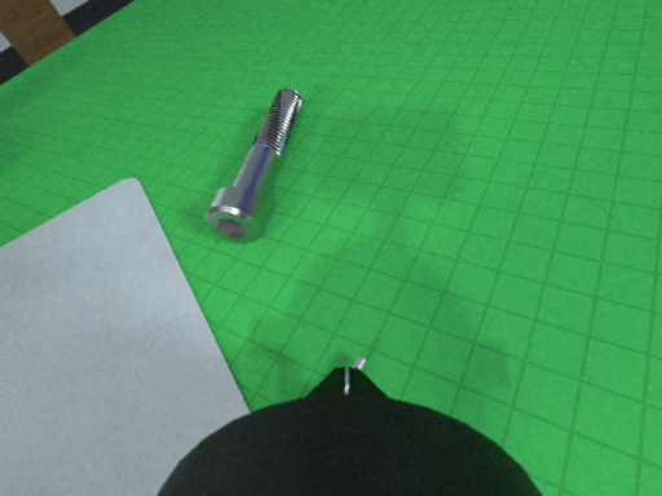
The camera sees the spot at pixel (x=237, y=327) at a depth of 18.2 centimetres.
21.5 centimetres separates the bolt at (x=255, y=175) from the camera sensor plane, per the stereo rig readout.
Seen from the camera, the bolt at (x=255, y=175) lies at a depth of 21.5 centimetres.
